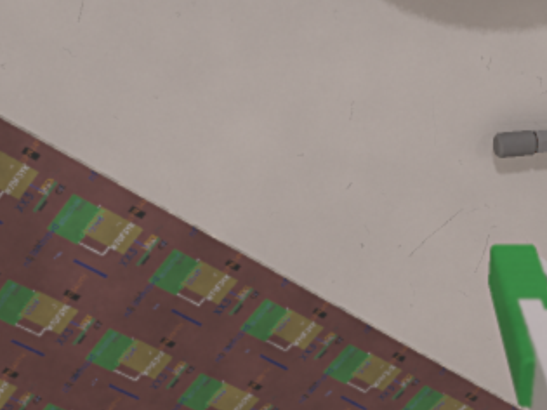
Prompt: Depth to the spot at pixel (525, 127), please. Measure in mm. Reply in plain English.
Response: It's 309 mm away.

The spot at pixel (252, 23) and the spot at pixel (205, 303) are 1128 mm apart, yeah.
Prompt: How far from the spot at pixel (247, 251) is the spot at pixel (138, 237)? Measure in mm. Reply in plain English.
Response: I get 1009 mm.

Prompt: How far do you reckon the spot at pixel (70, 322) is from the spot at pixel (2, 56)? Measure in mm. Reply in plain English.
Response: Straight line: 1137 mm.

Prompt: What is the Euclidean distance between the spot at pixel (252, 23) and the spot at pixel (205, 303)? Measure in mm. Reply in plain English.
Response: 1128 mm, going by the figure you gave.

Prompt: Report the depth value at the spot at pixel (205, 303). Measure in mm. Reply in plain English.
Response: Depth: 1385 mm.

